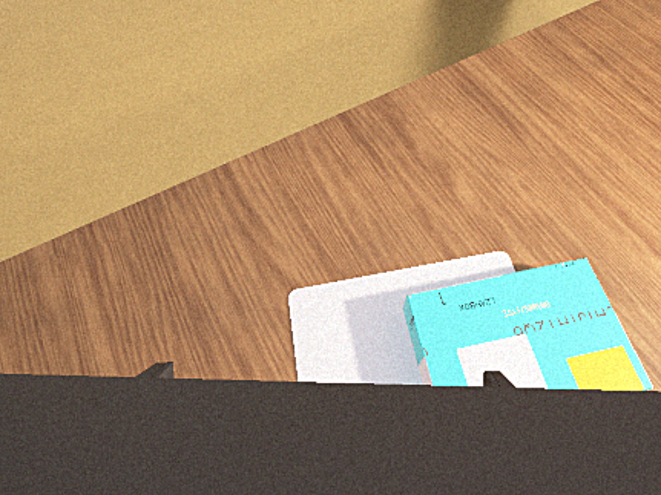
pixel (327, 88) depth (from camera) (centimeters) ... 135.9
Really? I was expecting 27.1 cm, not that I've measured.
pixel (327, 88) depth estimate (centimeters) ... 135.9
